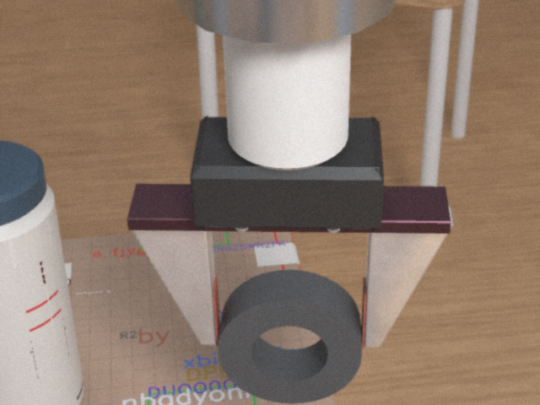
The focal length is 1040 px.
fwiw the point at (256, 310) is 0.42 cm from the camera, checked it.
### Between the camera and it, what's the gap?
It looks closer to 0.419 m, so I'd double-check that 0.42 cm.

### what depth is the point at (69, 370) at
Approximately 0.518 m

